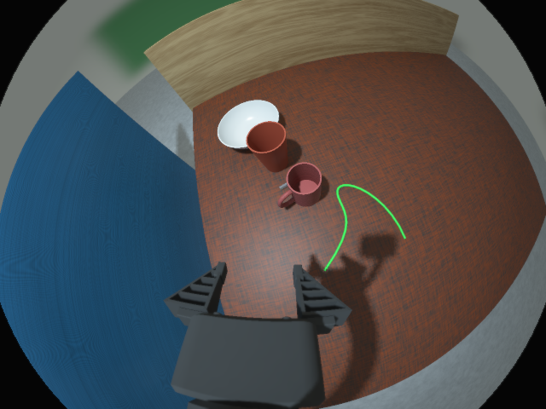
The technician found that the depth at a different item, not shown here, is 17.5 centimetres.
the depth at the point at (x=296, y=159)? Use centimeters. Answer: around 44.2 centimetres
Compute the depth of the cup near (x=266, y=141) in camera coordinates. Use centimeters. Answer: around 41.6 centimetres
